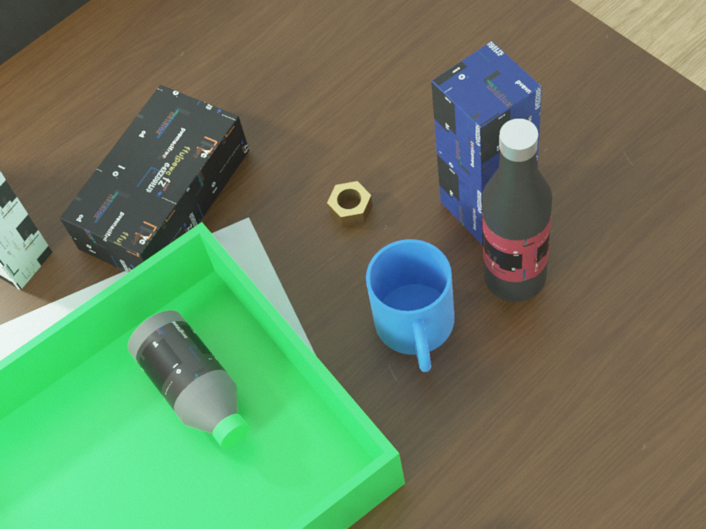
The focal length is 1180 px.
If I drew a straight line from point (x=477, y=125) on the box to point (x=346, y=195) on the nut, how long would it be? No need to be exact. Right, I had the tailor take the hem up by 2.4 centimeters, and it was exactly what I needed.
roughly 24 centimeters
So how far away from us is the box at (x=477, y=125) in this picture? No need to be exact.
roughly 99 centimeters
